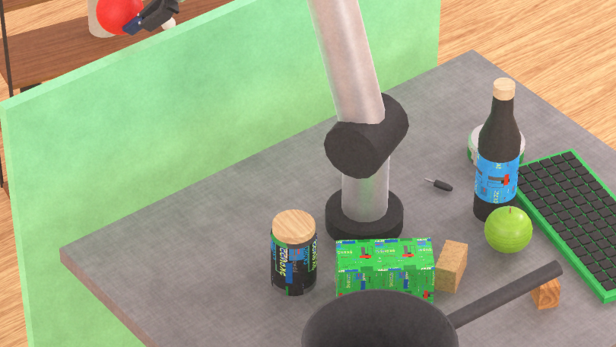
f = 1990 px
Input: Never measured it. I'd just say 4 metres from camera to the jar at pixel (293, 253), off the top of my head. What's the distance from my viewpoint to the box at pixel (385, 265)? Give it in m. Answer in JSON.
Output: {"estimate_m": 2.68}
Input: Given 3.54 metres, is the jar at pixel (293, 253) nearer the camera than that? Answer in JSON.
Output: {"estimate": true}
